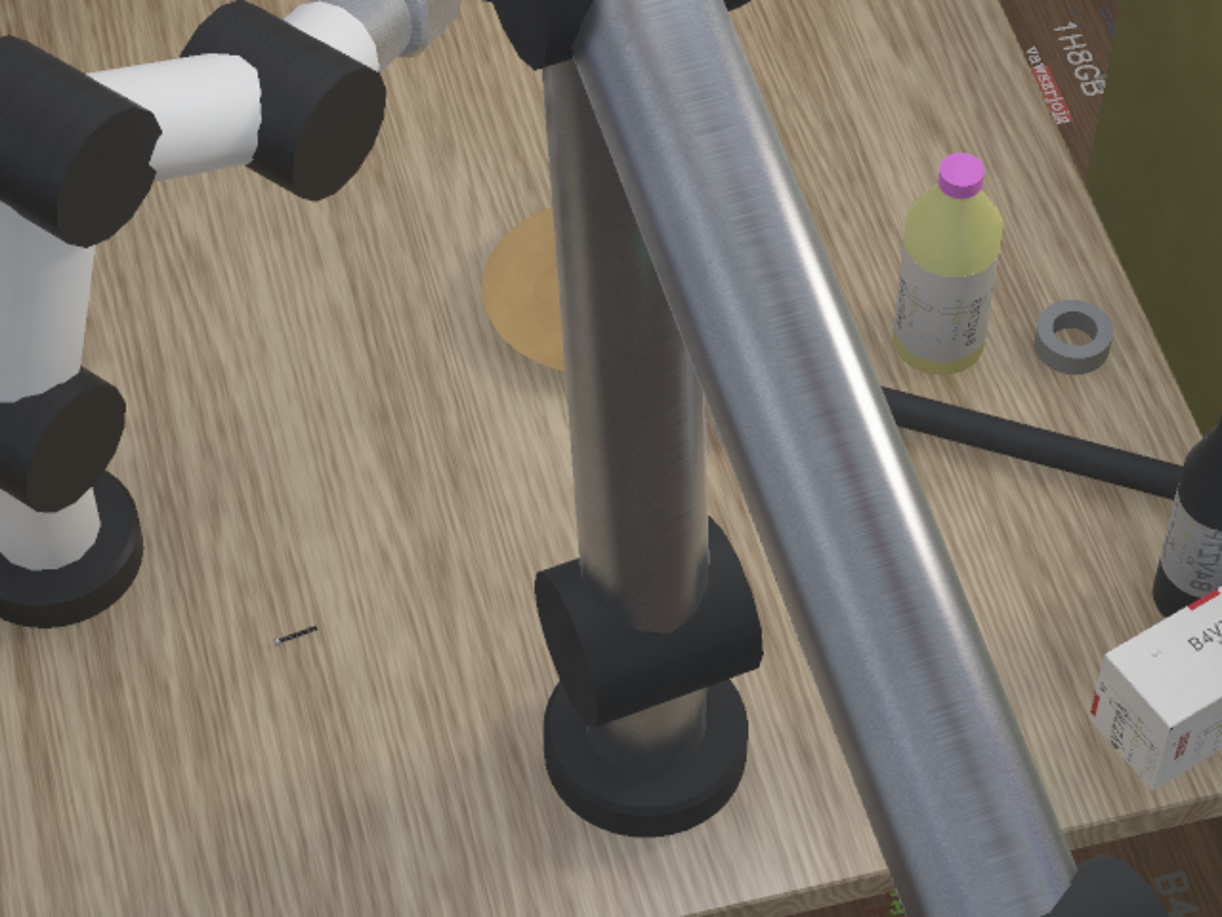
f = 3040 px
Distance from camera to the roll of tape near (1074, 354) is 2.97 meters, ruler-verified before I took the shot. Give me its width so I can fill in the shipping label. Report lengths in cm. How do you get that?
Distance = 297.0 cm (given)
Edges: (1035, 337), (1112, 337)
Size in pixels = 1112 - 1035 = 77 px
True size = distance * size in pixels / focal length = 297.0 * 77 / 3040 = 7.5 cm
